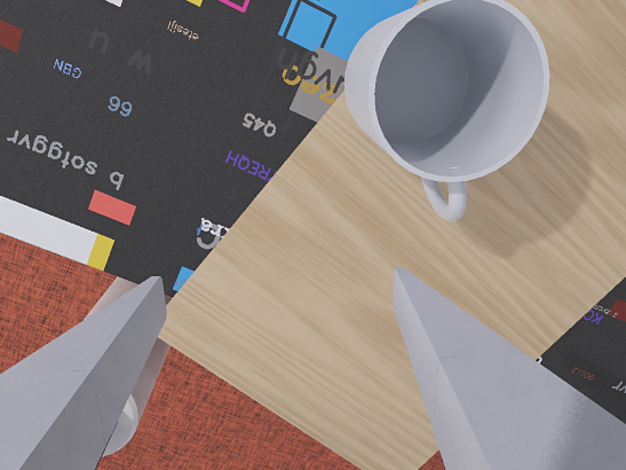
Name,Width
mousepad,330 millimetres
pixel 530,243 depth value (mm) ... 396
